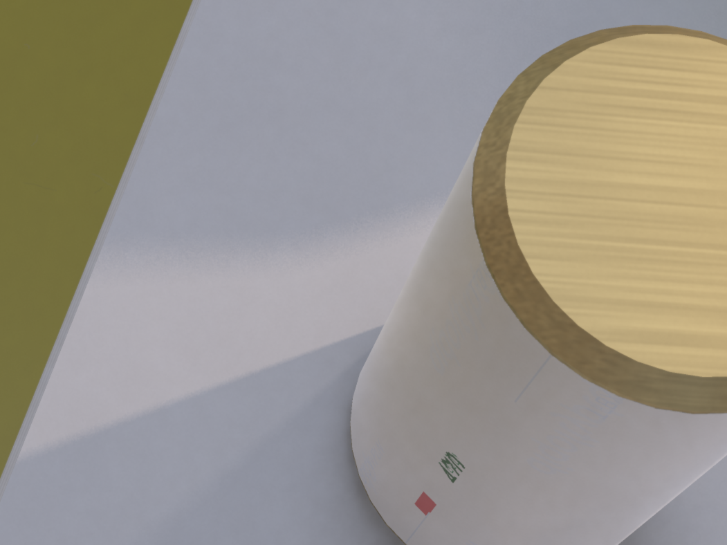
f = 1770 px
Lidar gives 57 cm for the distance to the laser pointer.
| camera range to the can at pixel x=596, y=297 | 26.2 cm. |
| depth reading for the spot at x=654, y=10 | 43.2 cm. |
